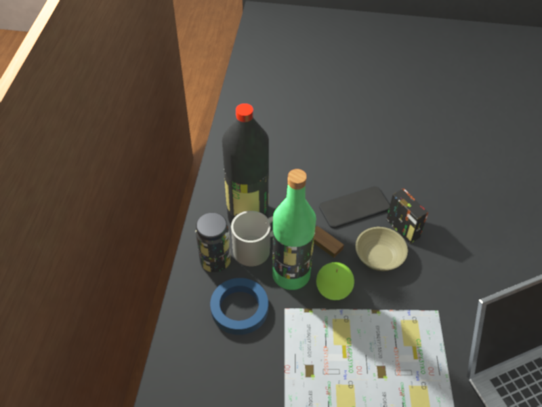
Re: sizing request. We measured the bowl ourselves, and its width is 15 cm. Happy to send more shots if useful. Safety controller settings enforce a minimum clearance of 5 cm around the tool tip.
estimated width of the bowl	15 cm
